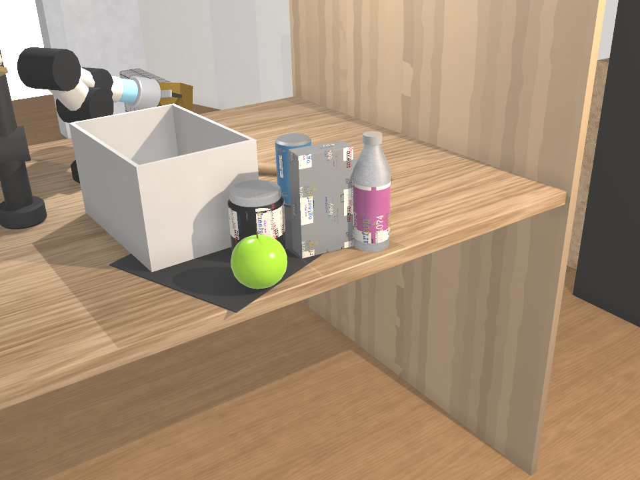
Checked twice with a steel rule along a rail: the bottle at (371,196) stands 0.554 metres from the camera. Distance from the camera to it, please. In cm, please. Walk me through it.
Distance ≈ 55.4 cm (as stated)
There's nothing to calculate: the depth is 55.4 cm.
